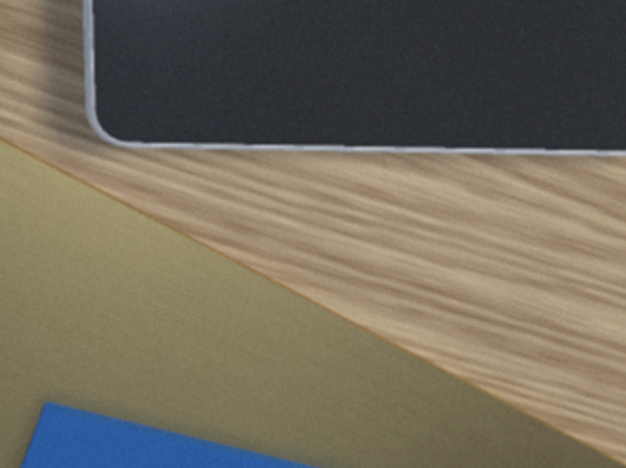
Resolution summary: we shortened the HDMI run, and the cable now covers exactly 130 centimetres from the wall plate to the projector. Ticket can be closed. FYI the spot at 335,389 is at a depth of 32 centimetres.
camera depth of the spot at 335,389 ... 32 centimetres
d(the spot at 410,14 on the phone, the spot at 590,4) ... 4.2 centimetres
